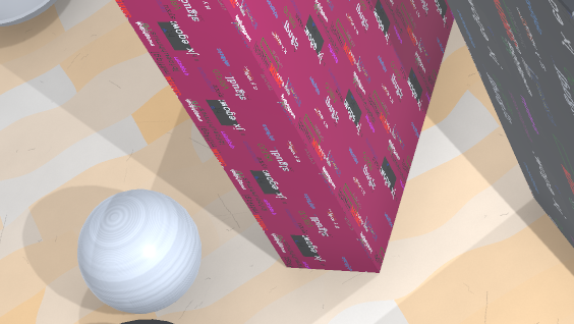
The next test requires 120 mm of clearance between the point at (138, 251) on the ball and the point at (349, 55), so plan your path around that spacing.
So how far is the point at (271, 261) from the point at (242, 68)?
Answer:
184 mm
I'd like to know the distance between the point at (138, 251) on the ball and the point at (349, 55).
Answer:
151 mm
